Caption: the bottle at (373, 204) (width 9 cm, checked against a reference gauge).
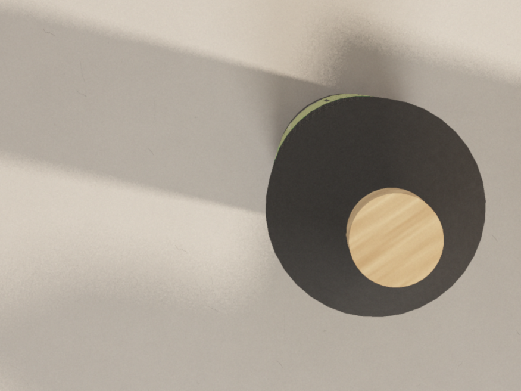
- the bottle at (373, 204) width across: 9 cm
